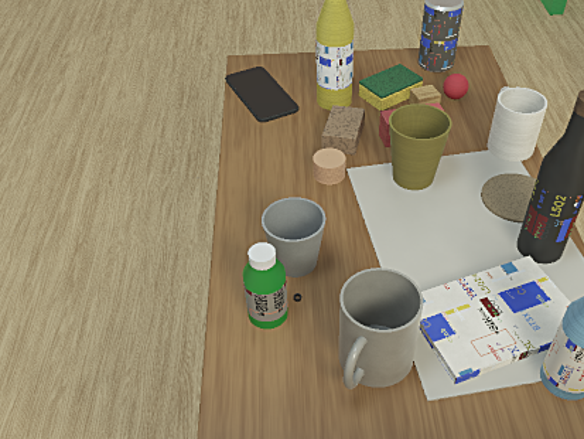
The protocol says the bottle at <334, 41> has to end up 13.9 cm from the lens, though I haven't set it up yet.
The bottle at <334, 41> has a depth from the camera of 100.9 cm.
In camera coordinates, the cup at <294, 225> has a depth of 84 cm.
